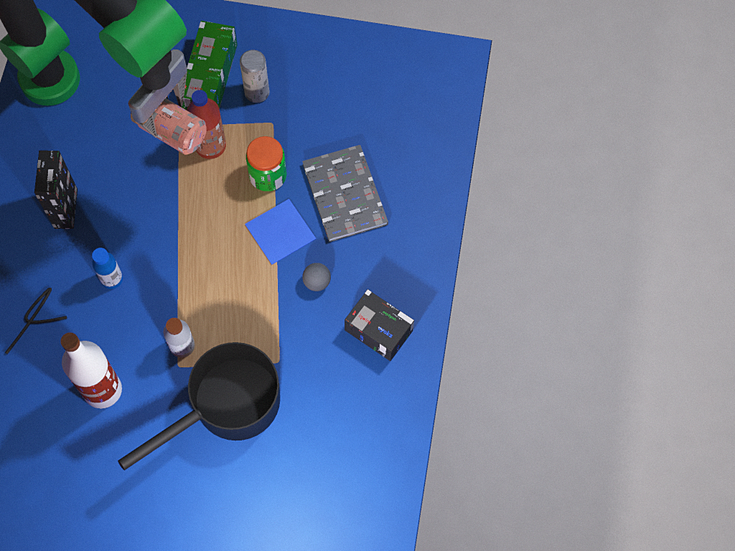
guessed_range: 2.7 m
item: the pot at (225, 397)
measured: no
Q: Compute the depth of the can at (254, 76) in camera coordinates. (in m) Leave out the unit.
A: 2.5
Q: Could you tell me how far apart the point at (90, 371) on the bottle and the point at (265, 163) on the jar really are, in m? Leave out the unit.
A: 0.6
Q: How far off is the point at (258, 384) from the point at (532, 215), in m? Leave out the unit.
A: 1.3
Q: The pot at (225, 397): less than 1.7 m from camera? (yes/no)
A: no
